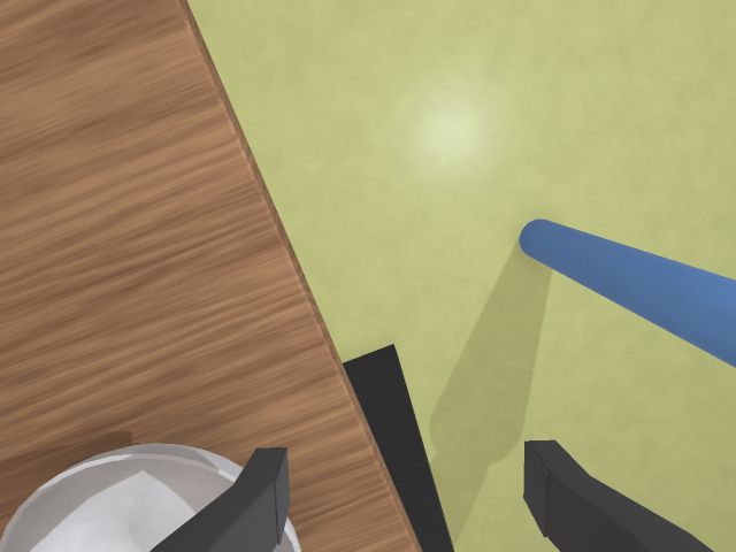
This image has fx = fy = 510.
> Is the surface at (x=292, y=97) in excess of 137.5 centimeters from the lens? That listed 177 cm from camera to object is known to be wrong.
No.
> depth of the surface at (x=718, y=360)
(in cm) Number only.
125.8
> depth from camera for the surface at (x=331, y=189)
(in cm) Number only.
111.2
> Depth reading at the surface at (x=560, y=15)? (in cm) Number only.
105.6
